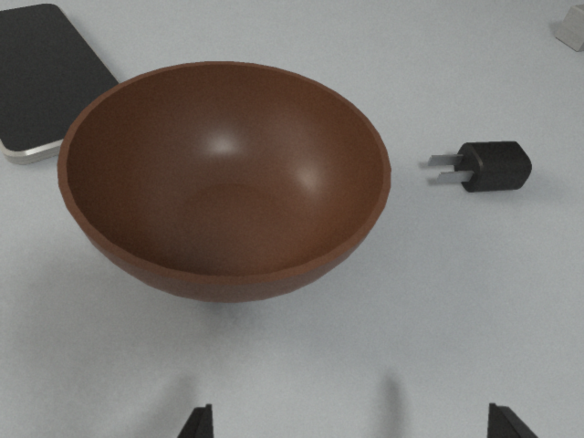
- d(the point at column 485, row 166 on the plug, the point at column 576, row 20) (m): 0.224
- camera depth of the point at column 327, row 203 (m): 0.207
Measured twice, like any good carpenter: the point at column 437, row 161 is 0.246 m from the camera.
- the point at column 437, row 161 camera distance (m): 0.246
